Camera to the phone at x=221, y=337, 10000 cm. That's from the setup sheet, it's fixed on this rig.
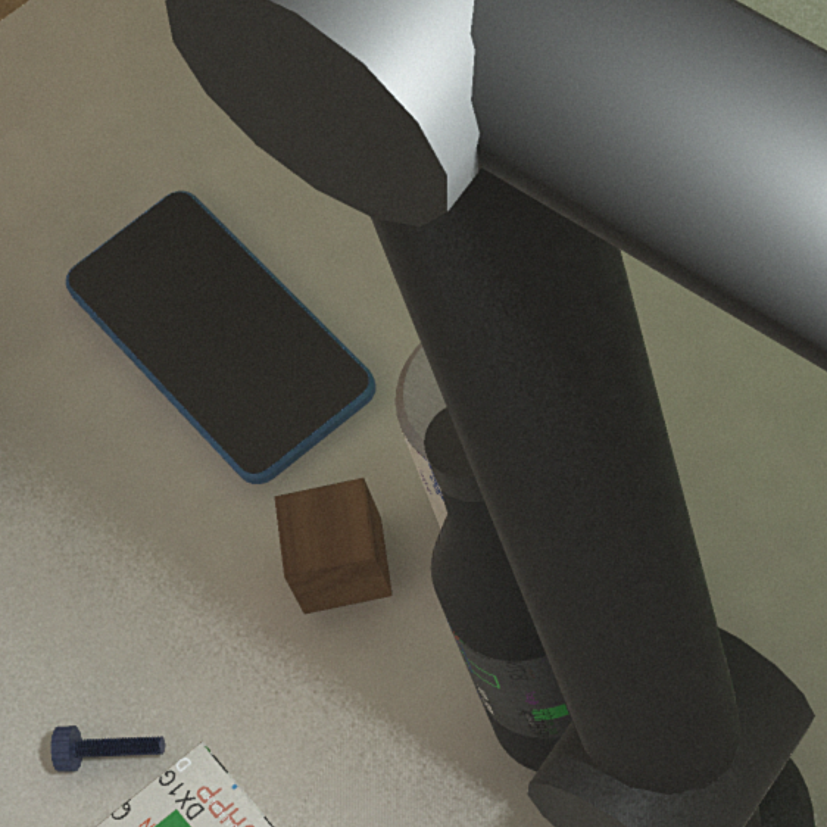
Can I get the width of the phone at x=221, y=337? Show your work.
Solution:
10000 cm can't be right, so I'll go by the picture.
Depth: about 115.4 cm
Endpoints: (161, 390), (279, 279)
Size in pixels = sqrt((279 - 161)^2 + (390 - 279)^2) = 162 px
Focal length: about 2540 px
Actual size = depth * size in pixels / focal length = 115.4 * 162 / 2540 = 7.4 cm
